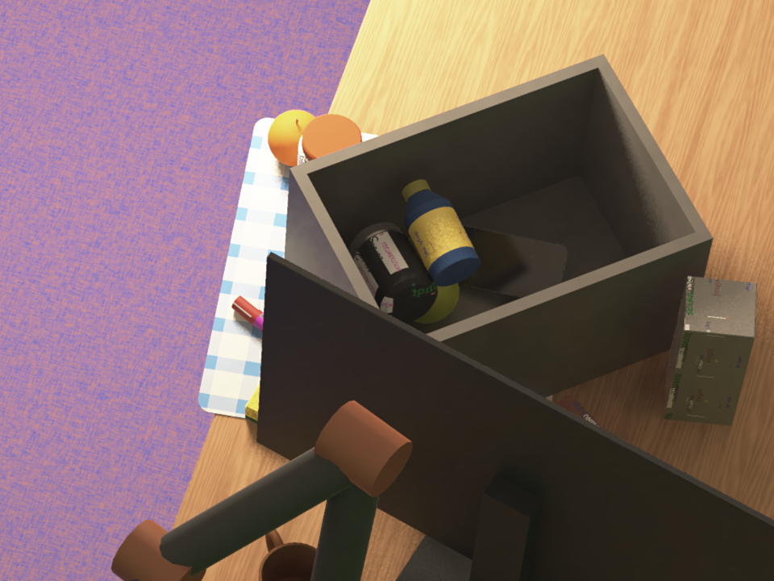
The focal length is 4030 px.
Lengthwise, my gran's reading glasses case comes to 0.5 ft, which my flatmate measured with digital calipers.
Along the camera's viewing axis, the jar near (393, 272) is 14.4 ft out.
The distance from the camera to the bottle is 14.3 ft.
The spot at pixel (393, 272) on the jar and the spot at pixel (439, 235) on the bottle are 0.2 ft apart.
